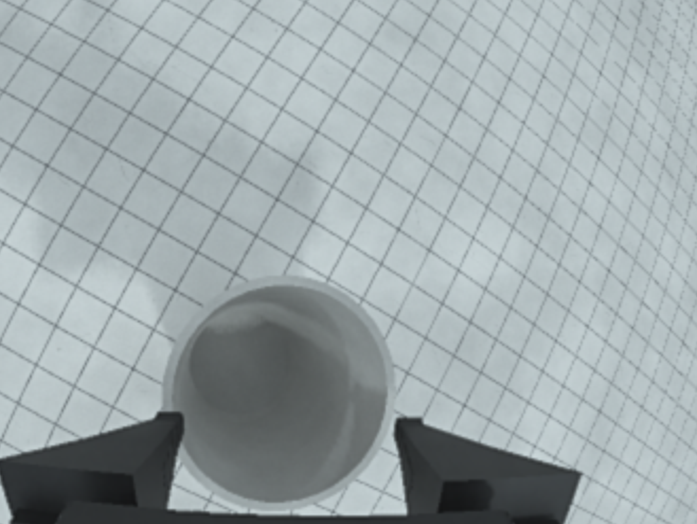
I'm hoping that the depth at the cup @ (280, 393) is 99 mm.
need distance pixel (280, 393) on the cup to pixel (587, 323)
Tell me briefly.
My estimate is 194 mm.
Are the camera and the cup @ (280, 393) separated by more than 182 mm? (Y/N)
Y
